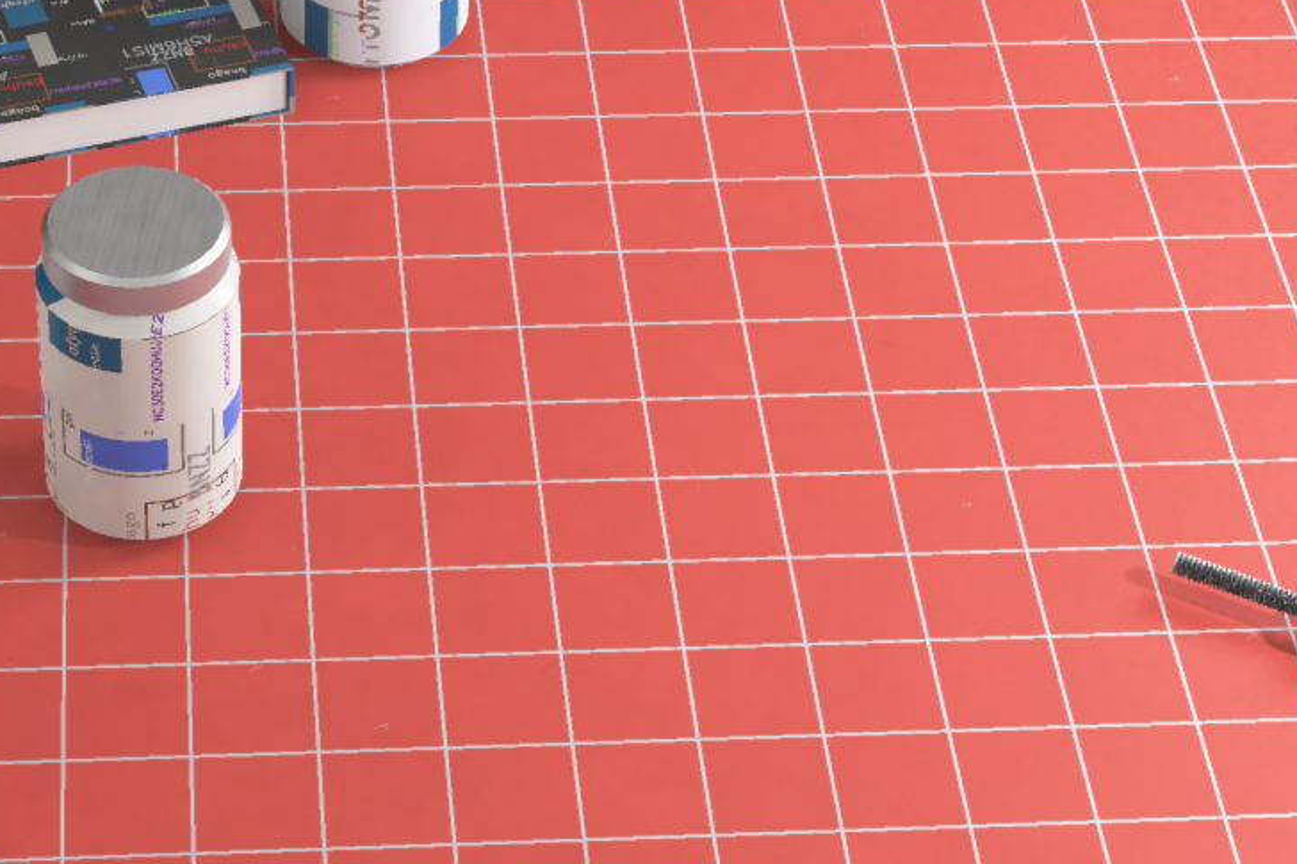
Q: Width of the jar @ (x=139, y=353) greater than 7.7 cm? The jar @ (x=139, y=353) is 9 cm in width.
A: Yes
